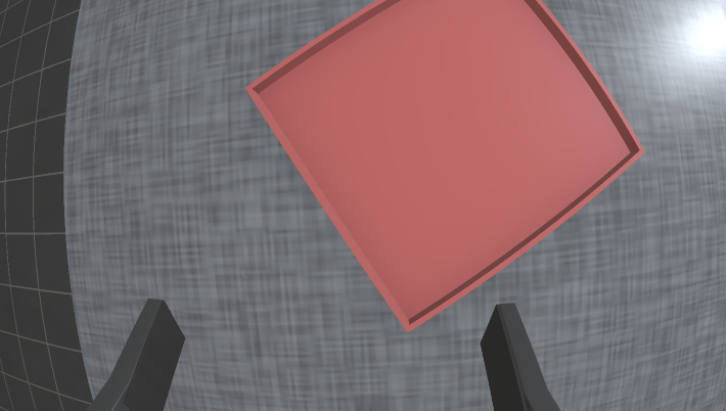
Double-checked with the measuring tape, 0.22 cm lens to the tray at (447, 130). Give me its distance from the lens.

I think there's been a mix-up: it looks like 0.218 m, not 0.22 cm.

